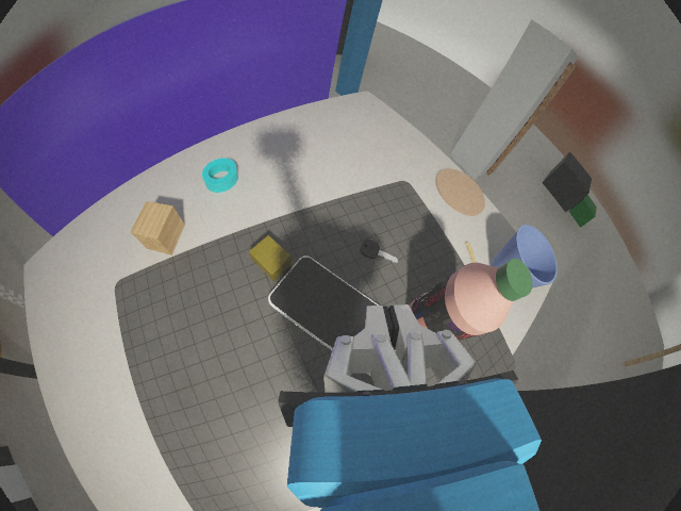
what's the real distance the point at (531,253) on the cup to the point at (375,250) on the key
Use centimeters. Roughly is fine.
25
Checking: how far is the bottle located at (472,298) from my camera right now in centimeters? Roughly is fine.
18
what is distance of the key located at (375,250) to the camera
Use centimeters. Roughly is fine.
32
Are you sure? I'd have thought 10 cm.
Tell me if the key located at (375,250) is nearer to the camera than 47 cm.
Yes.
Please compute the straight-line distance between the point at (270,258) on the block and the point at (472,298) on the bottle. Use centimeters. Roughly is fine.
20
